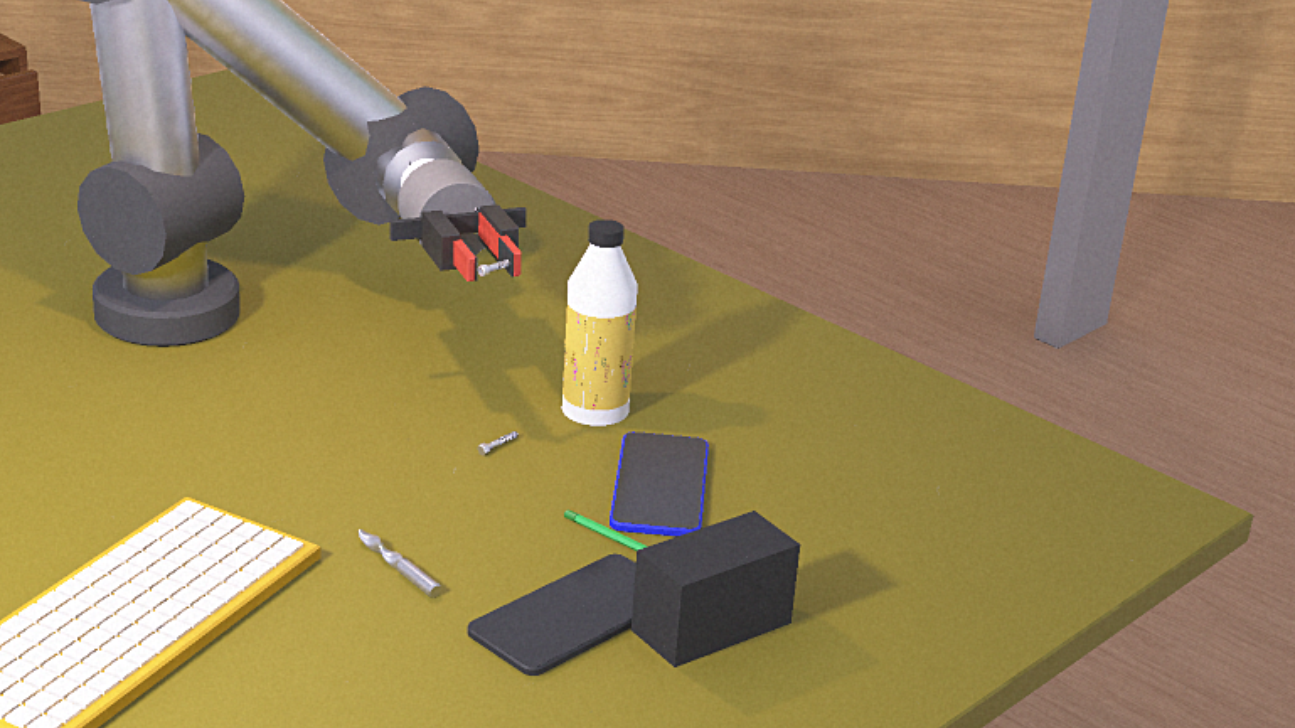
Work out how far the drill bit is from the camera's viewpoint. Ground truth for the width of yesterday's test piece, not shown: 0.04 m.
Around 1.59 m
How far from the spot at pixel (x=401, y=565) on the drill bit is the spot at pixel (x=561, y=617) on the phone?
Around 0.14 m
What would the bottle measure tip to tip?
Around 0.18 m
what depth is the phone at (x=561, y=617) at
Around 1.55 m
